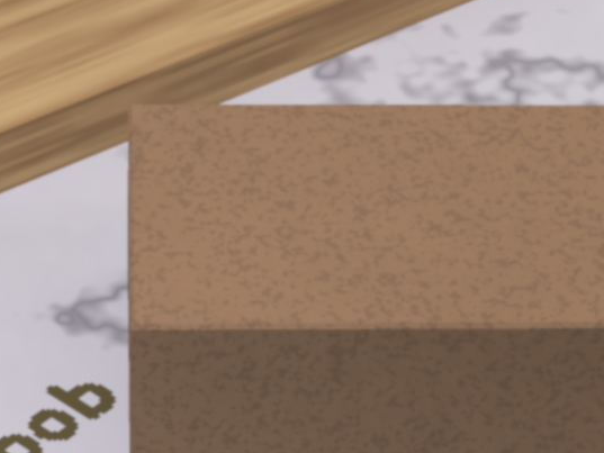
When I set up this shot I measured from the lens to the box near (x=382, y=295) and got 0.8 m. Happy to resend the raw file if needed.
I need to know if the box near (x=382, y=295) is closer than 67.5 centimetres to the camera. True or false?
false
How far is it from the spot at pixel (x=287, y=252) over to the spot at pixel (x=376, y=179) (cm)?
about 3.7 centimetres
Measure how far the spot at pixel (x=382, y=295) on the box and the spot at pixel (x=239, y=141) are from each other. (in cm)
about 6.8 centimetres
